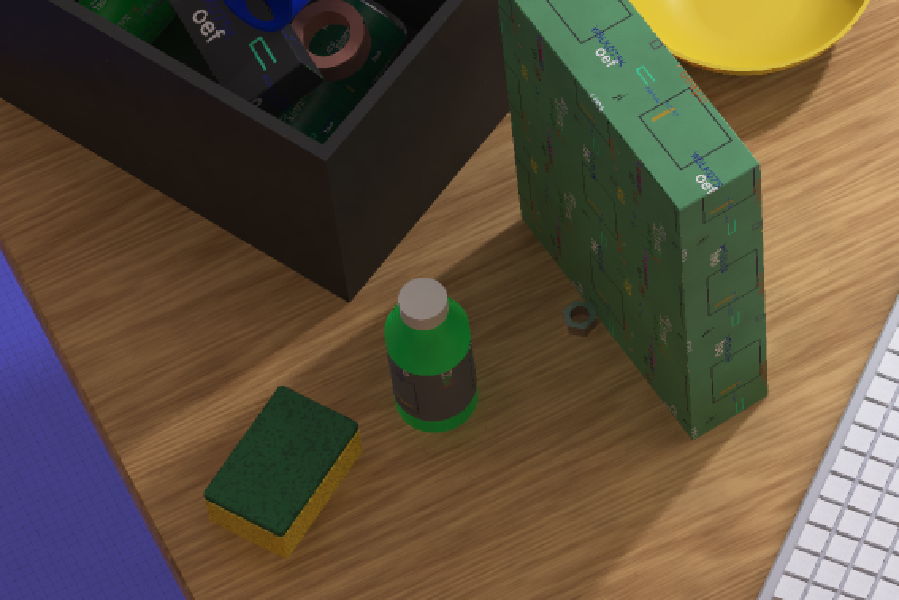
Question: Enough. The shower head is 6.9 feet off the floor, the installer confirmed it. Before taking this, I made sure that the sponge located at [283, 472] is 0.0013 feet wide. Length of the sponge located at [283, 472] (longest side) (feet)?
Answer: ~0.3 feet

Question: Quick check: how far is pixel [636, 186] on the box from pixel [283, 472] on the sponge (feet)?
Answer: ~1 foot

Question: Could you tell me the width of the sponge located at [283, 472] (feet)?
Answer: It looks closer to 0.2 feet, so I'd double-check that 0.0013 feet.

